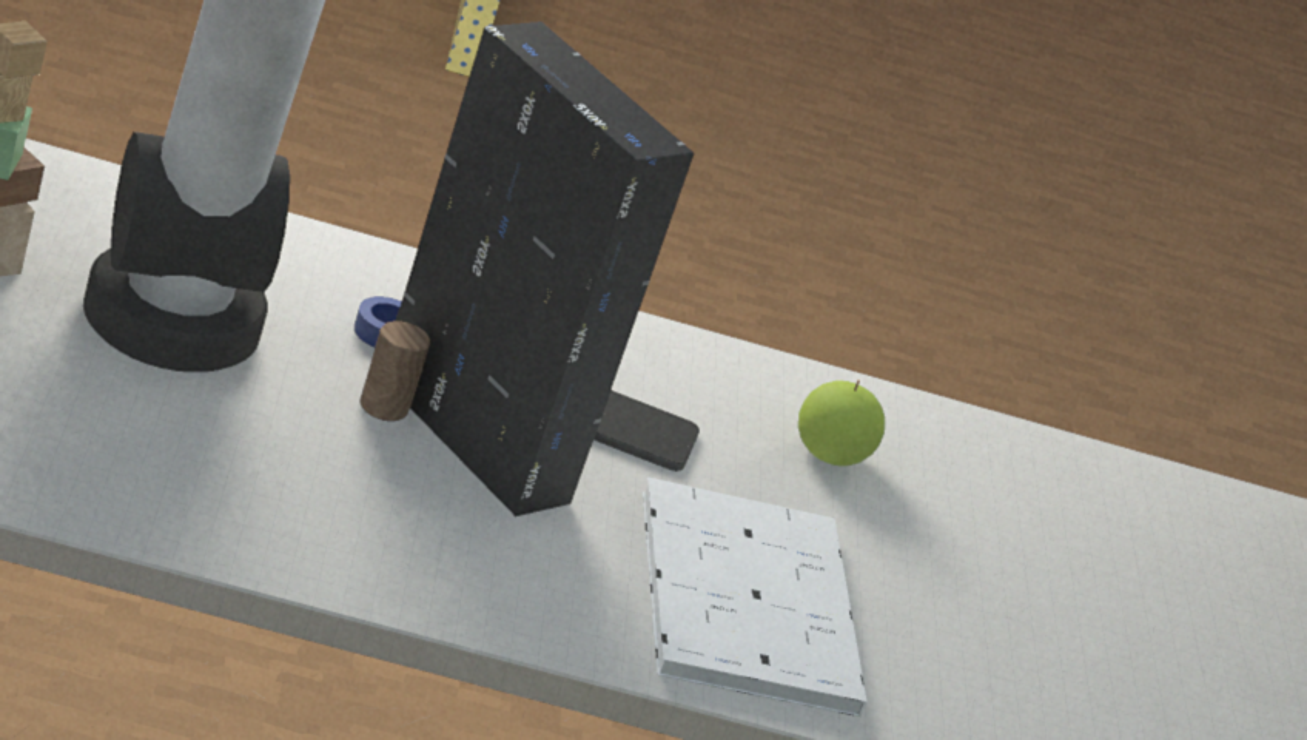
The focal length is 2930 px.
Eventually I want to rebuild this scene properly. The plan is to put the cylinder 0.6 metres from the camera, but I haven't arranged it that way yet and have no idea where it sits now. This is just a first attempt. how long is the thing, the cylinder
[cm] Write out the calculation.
Distance from the camera ~ 222.2 cm
Opposite edges: (380, 418), (409, 323)
Span in the image = sqrt((409 - 380)**2 + (418 - 323)**2) = 99 px
Real span = distance from the camera * span in the image / focal length = 222.2 * 99 / 2930 = 7.5 cm
